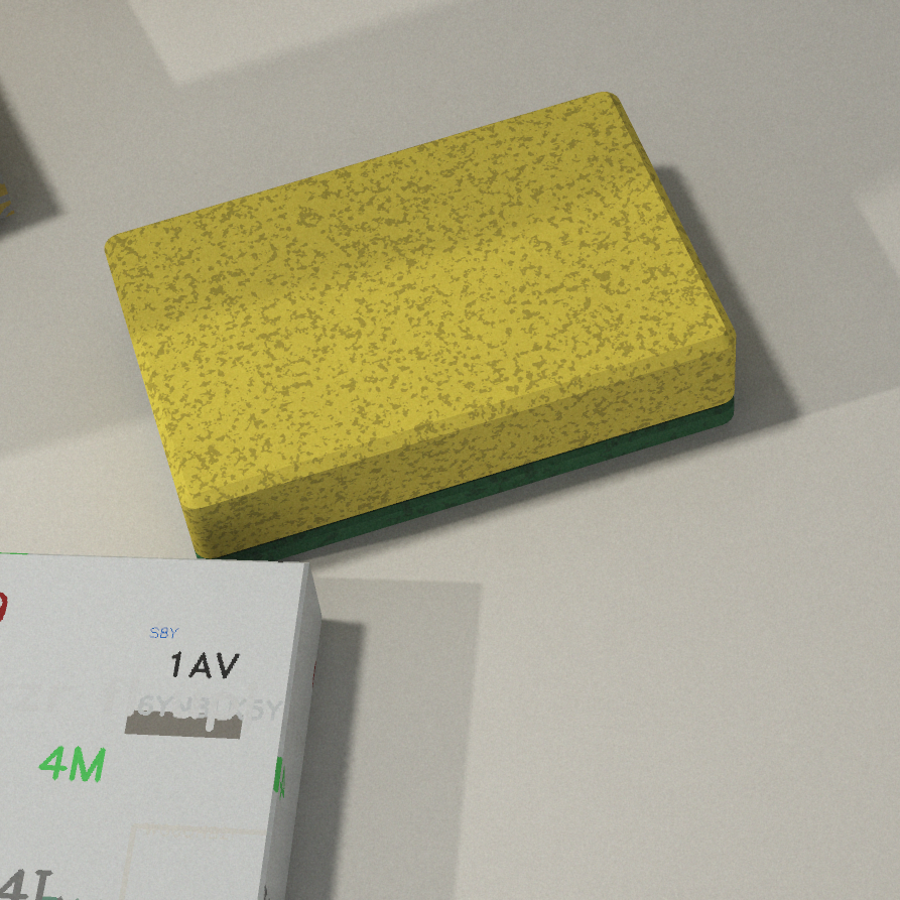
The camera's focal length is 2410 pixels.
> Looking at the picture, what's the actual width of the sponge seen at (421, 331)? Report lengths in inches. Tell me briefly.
Close to 2.9 in.
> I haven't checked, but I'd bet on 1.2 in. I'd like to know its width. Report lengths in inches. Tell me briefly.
Something like 2.9 in.
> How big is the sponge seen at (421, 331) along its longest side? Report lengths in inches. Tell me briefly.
Around 4.3 in, longest side.
